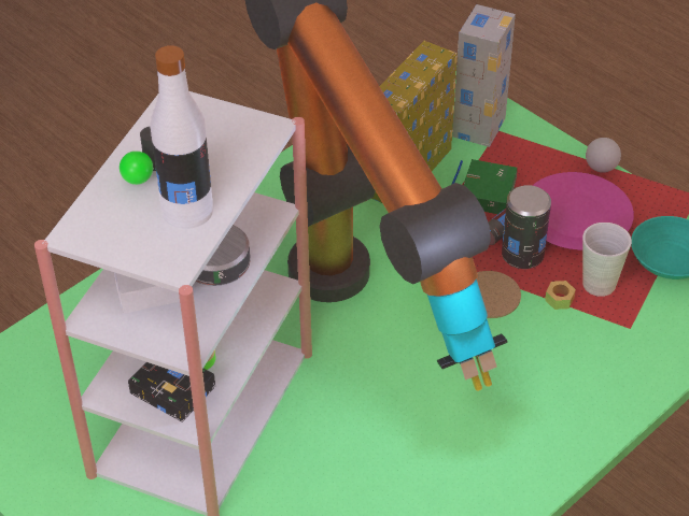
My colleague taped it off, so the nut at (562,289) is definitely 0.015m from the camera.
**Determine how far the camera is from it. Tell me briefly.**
It looks closer to 2.24m, so I'd double-check that 0.015m.

